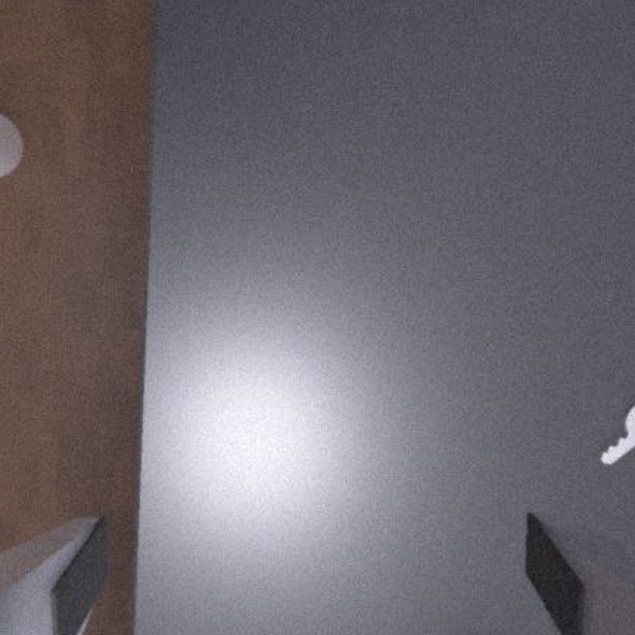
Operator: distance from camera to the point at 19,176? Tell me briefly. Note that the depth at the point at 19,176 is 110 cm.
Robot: You said it's 110 cm.
